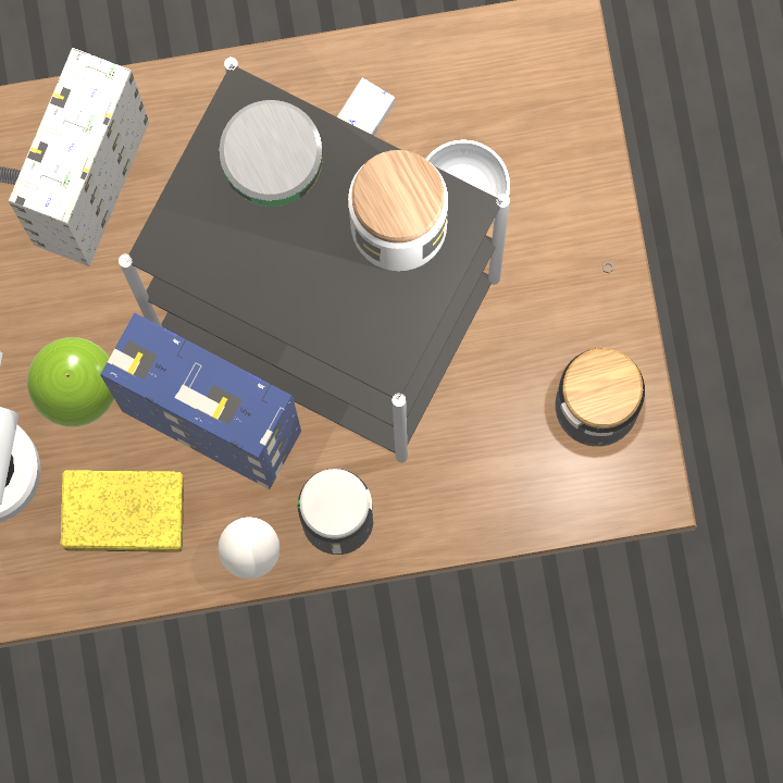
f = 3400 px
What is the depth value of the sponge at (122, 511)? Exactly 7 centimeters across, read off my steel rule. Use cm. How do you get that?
Real size = 7.0 cm (from the question)
Opposite edges: (121, 551), (122, 471)
Apparent size = sqrt((122 - 121)^2 + (551 - 471)^2) = 80 px
Distance = focal length * real size / apparent size = 3400 * 7.0 / 80 = 297.5 cm
